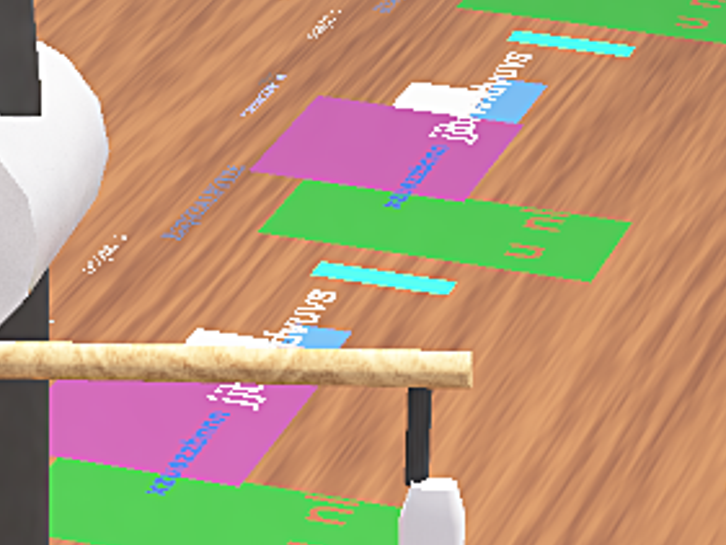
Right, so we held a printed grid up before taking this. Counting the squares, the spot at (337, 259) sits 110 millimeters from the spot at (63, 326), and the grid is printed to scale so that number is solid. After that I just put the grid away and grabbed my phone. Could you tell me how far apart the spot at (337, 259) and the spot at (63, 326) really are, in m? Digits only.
0.11
